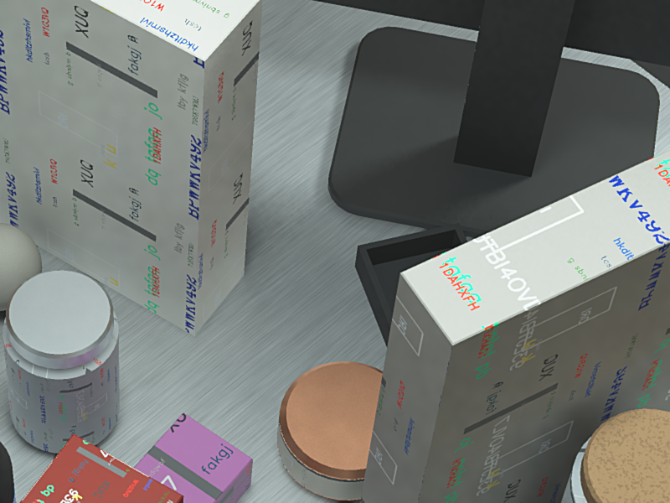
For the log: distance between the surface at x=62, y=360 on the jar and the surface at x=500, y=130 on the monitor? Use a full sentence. Taking depth into account, the surface at x=62, y=360 on the jar and the surface at x=500, y=130 on the monitor are 36.5 centimeters apart.
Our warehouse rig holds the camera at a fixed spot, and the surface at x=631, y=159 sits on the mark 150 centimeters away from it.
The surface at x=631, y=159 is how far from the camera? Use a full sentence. The surface at x=631, y=159 is at a depth of 150 centimeters.
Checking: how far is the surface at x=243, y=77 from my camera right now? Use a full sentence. The surface at x=243, y=77 has a depth from the camera of 123.8 centimeters.
